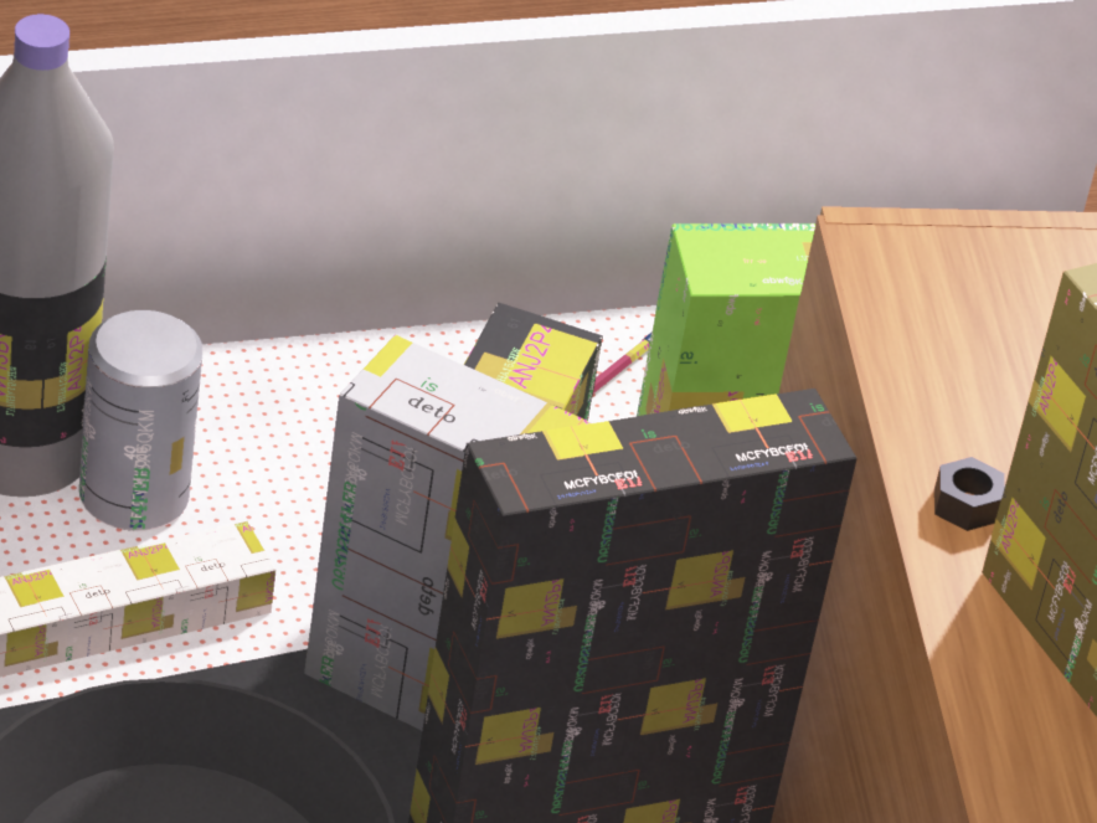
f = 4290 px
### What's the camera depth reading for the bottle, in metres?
roughly 2.42 m

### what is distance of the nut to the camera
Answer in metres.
roughly 2.14 m

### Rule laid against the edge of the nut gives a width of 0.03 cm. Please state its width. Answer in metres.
0.03 cm can't be right. It looks like about 0.03 m.

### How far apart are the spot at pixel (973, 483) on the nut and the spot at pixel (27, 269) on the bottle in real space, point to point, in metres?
roughly 0.58 m

